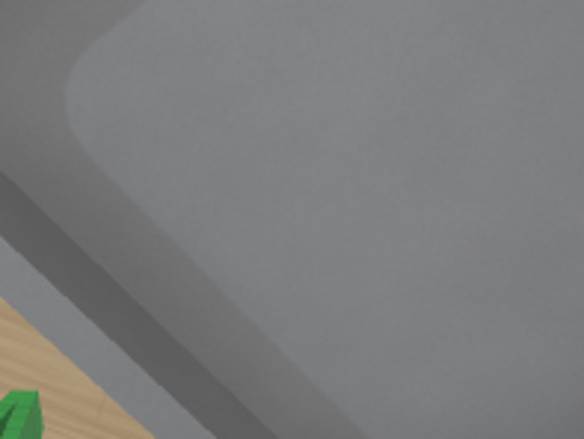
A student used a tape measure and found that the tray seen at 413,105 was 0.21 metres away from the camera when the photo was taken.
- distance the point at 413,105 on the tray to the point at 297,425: 0.072 metres
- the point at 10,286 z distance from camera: 0.209 metres
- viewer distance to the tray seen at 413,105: 0.21 metres
